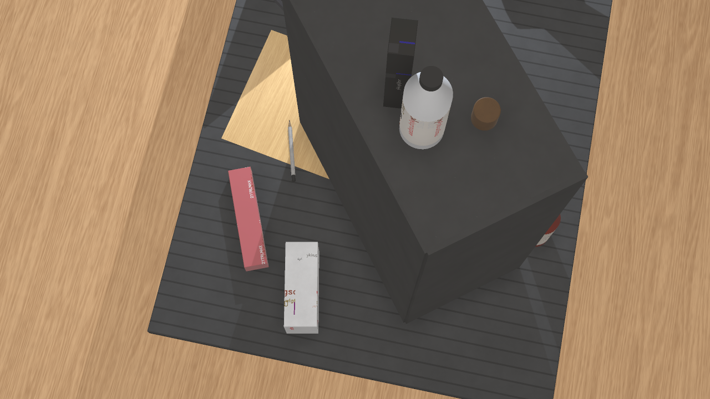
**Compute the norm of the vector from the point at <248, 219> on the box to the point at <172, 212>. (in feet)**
2.9

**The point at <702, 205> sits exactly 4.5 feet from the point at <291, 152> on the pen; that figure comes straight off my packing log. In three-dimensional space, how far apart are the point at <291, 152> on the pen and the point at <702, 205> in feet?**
4.5

